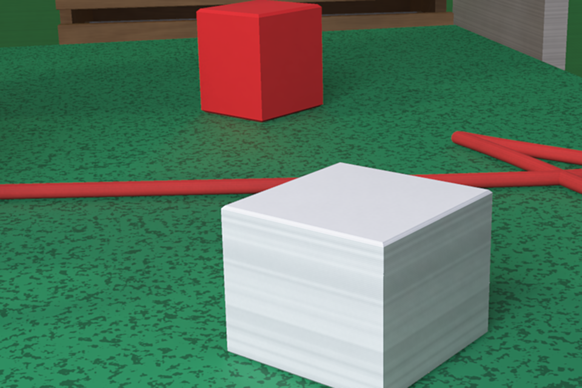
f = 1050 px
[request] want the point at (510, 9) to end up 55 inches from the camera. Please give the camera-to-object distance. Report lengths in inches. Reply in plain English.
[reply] It's roughly 72.6 inches from the lens.
